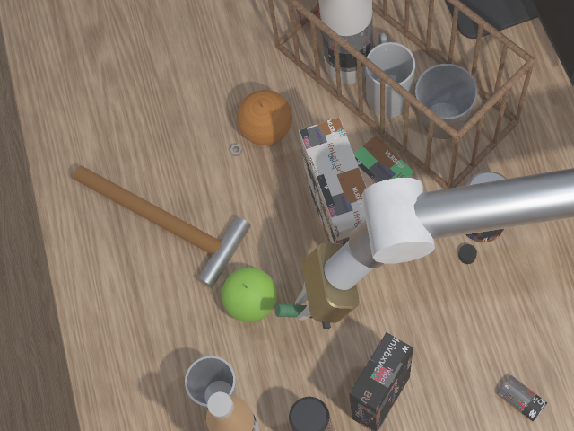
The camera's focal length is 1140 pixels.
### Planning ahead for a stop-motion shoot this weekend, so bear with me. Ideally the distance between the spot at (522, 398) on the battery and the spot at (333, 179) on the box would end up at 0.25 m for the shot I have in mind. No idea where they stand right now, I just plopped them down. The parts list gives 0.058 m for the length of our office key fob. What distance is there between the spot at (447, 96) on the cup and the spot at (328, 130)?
0.28 m

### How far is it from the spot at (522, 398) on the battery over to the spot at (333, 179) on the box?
0.4 m

